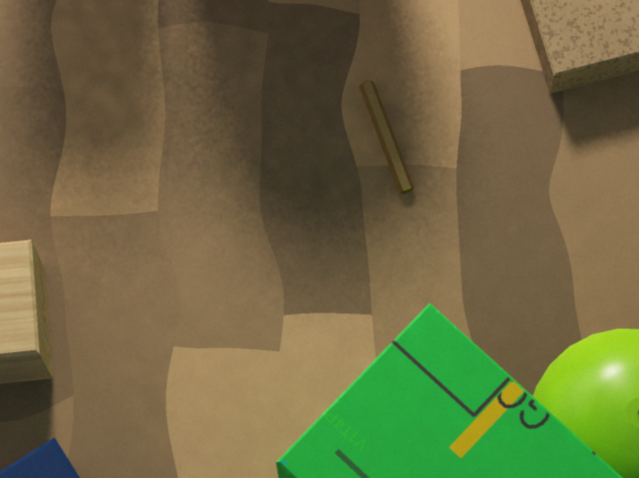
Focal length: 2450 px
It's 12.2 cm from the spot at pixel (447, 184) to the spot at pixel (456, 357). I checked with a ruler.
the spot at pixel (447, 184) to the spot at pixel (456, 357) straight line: 12.2 cm
